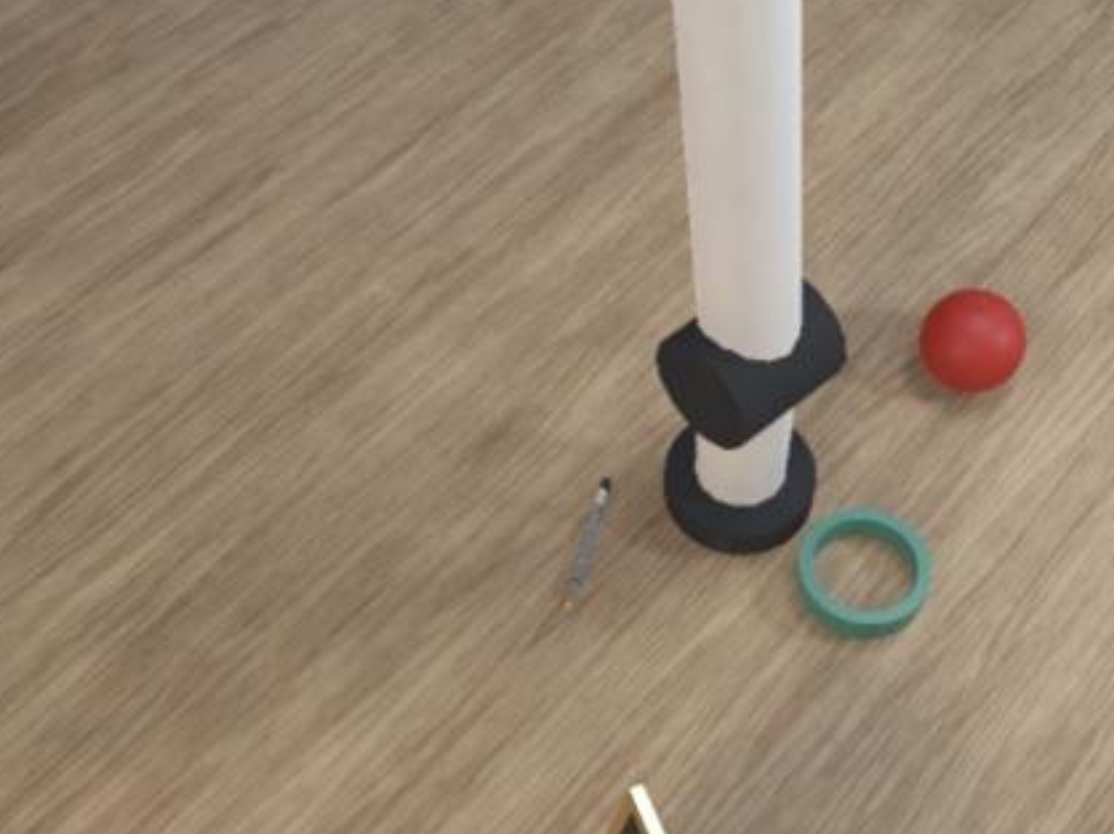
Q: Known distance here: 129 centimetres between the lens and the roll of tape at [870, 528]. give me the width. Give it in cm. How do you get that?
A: Depth ≈ 129.0 cm, as given
Edges: (798, 574), (931, 574)
Apparent size = 931 − 798 = 133 px
Focal length ≈ 1400 px
True size = depth × apparent size ÷ focal length = 129.0 × 133 ÷ 1400 = 12.3 cm
